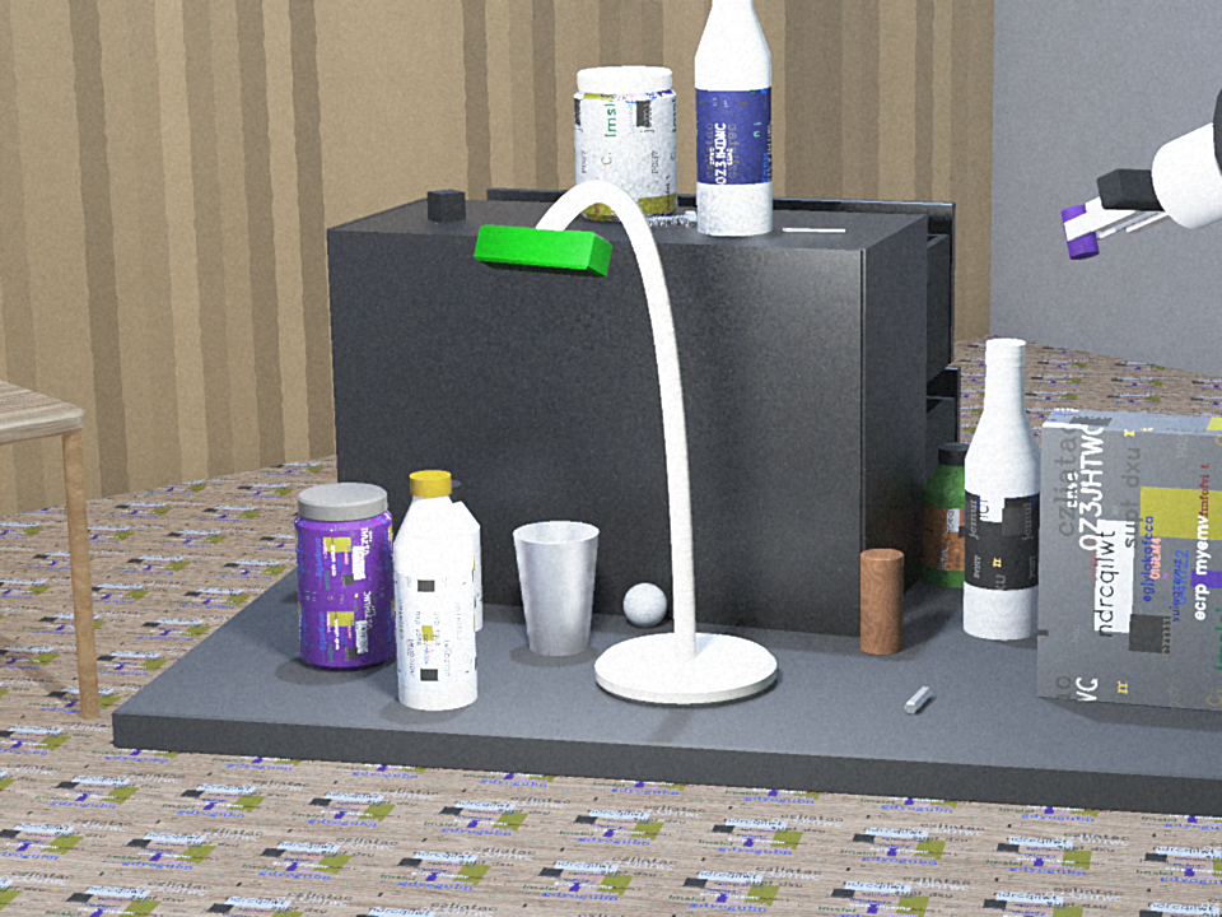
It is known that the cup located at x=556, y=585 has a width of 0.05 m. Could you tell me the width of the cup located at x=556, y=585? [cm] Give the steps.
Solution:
True size = 5.0 cm (your figure)
No estimate is needed, so the answer is 5.0 cm.
